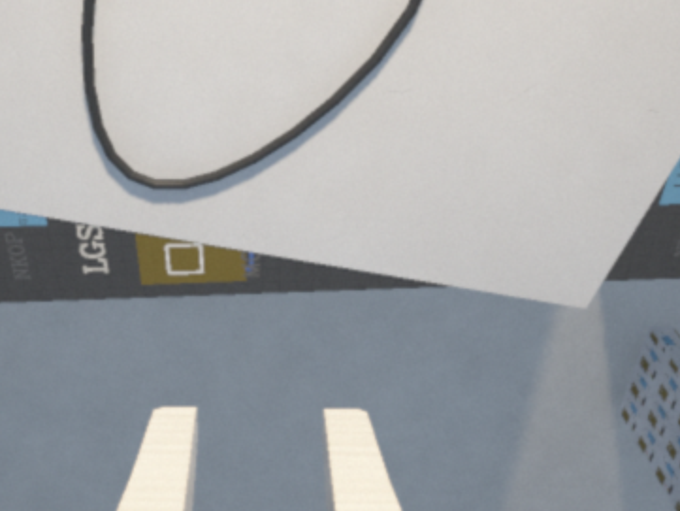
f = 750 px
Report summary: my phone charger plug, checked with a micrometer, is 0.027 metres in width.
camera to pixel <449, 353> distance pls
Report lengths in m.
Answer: approx. 1.83 metres
